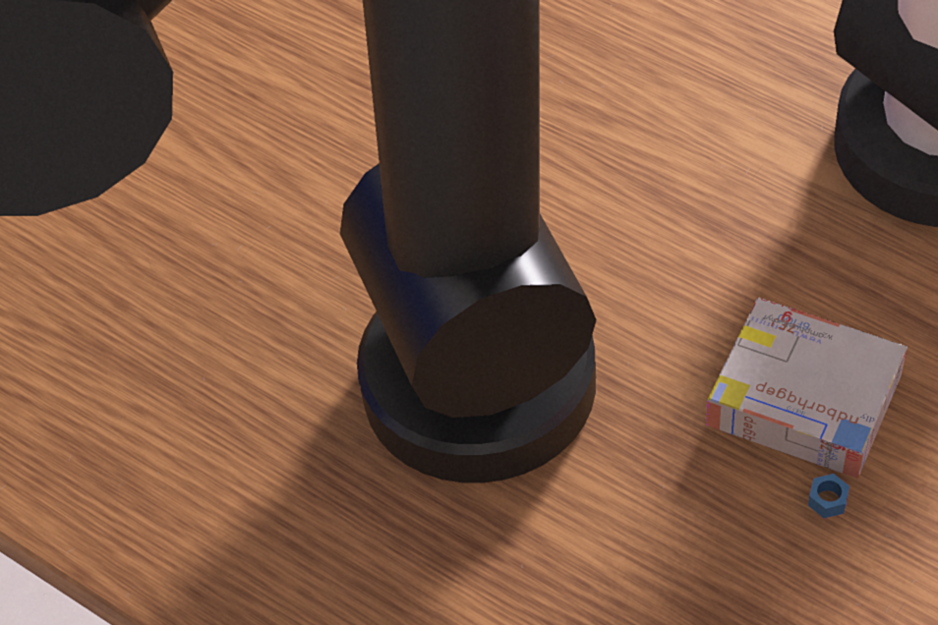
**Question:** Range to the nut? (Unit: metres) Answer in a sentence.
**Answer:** I'd estimate 0.94 m.

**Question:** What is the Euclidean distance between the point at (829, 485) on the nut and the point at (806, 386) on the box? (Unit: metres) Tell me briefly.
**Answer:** Close to 0.054 m.

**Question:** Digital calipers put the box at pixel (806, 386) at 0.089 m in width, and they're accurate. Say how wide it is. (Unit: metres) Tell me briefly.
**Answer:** Using the given value, 0.089 m.

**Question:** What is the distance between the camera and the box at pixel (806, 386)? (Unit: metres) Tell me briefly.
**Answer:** 0.952 m.

